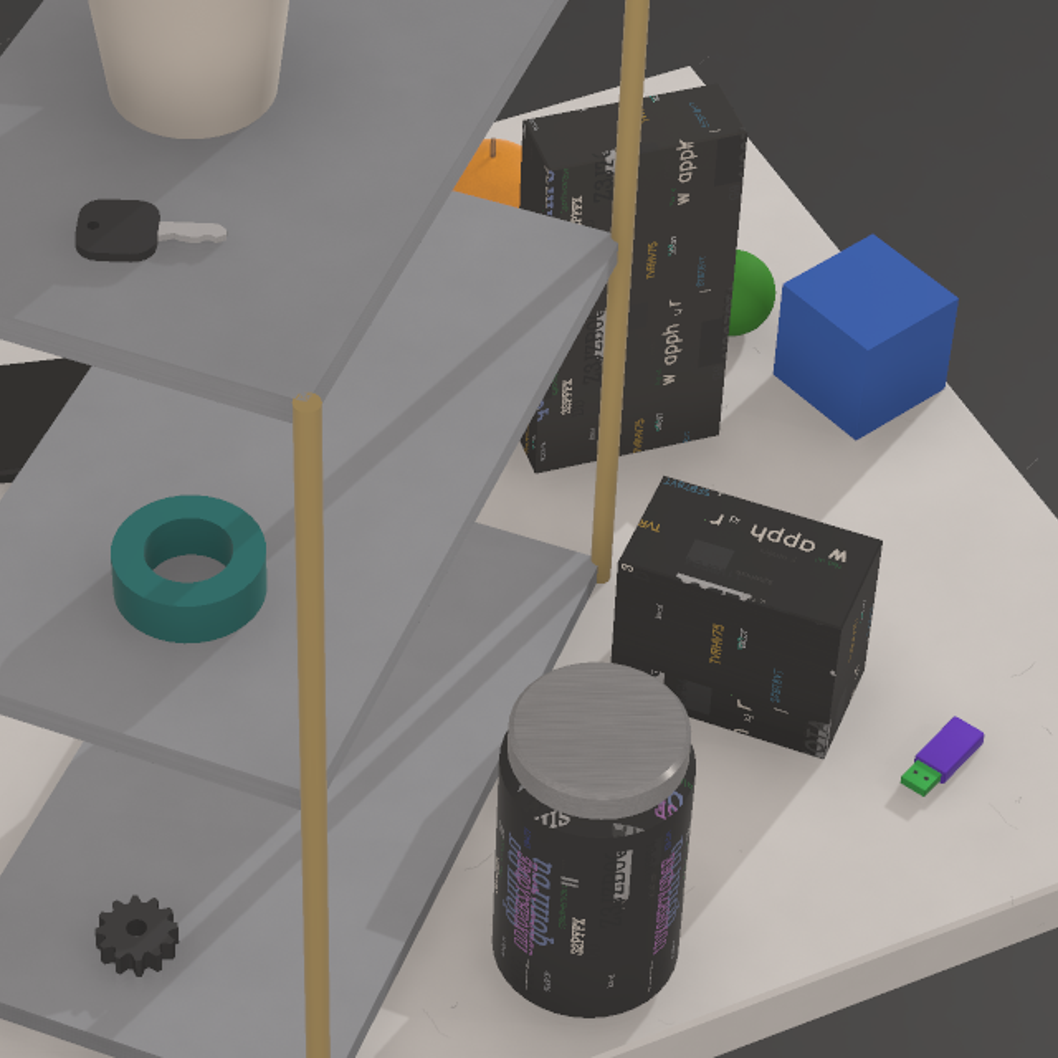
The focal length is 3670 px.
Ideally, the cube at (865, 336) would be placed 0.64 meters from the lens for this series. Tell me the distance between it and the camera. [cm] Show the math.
Real size ~ 8.7 cm
Edge pixels: (792, 277), (936, 392)
Size in pixels = sqrt((936 - 792)**2 + (392 - 277)**2) = 184 px
Distance = focal length * real size / size in pixels = 3670 * 8.7 / 184 = 173.5 cm
